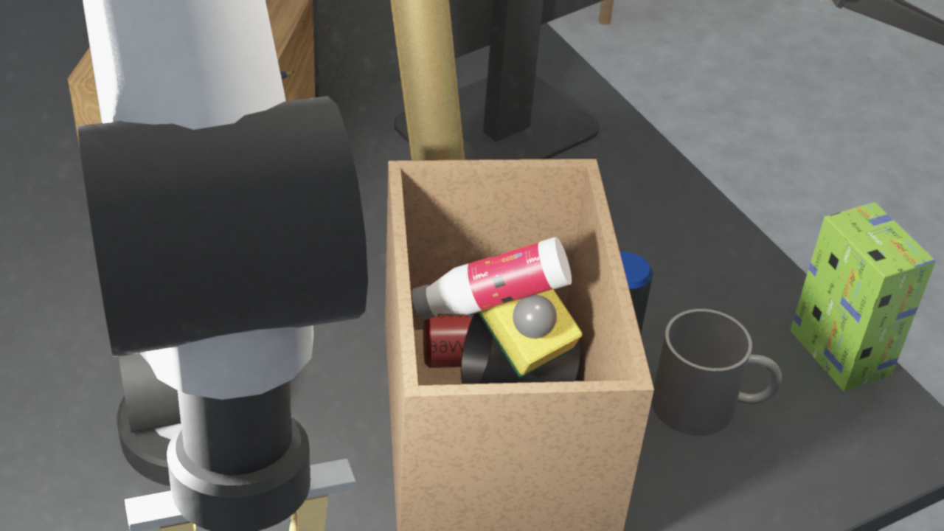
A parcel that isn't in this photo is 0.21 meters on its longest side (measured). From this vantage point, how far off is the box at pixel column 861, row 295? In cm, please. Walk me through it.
Actual size ~ 17.8 cm
Edge pixels: (828, 374), (889, 216)
Size in pixels = sqrt((889 - 828)**2 + (374 - 216)**2) = 169 px
Focal length ~ 1370 px
Depth = focal length * actual size / size in pixels = 1370 * 17.8 / 169 = 144.3 cm
